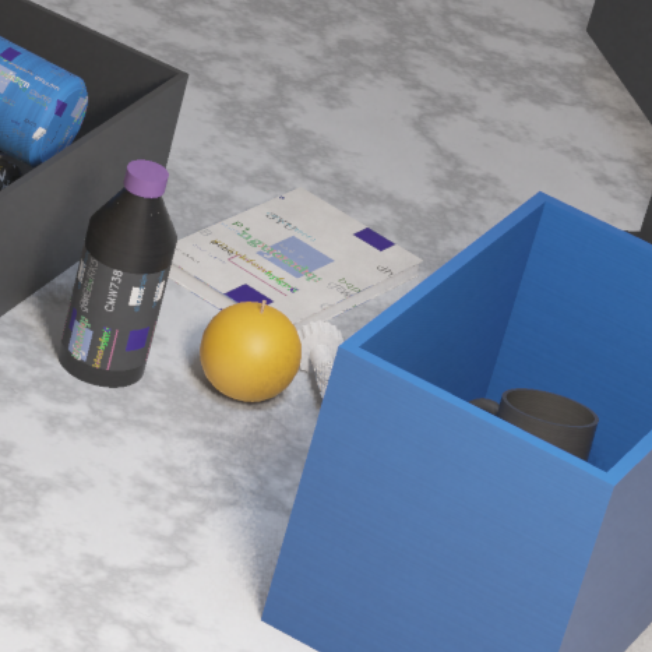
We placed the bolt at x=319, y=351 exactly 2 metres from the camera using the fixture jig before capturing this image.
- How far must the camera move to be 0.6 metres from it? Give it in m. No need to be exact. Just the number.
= 1.4
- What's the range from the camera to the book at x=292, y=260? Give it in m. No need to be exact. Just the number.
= 2.1
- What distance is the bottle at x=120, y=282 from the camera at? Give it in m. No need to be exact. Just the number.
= 1.9
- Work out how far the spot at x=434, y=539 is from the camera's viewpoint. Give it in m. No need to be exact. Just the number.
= 1.7
